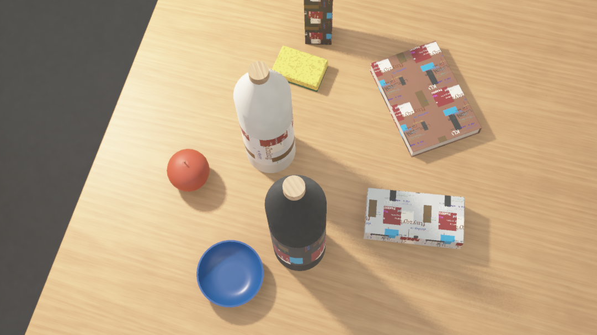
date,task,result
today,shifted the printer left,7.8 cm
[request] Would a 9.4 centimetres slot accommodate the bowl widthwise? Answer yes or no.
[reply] No.
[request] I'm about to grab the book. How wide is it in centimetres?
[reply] 13.3 centimetres.
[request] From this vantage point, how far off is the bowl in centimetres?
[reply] 129.7 centimetres.
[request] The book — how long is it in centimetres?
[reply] 18.9 centimetres.
